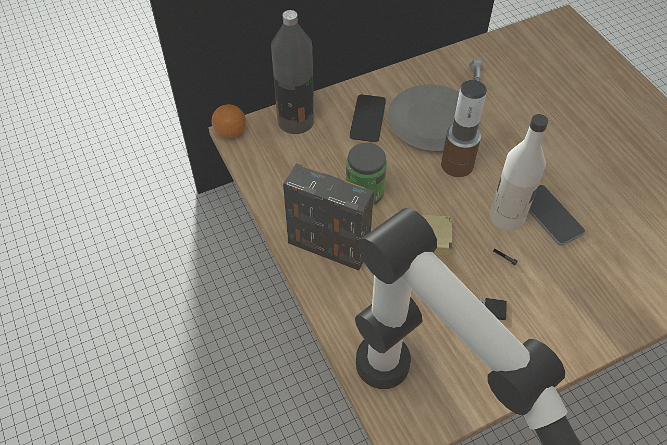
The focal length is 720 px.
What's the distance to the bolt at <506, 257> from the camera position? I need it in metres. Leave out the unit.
1.5
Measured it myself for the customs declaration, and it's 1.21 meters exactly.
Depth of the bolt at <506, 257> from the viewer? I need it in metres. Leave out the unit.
1.21
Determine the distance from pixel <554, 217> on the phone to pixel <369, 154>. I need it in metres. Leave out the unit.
0.34
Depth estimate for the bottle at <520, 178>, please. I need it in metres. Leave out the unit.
1.14
